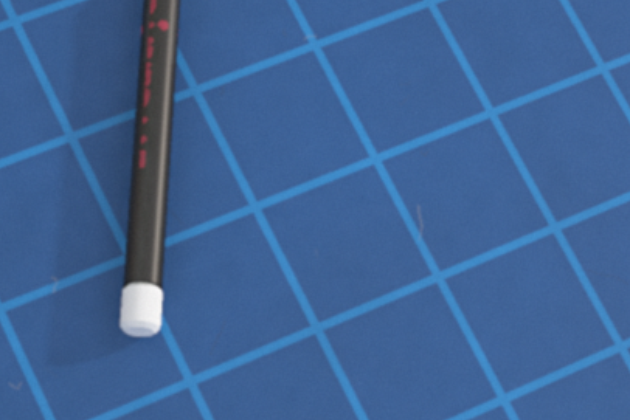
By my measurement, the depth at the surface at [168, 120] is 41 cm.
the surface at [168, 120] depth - 41 cm
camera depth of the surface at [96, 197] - 40.8 cm
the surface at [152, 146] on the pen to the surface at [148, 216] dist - 1.7 cm
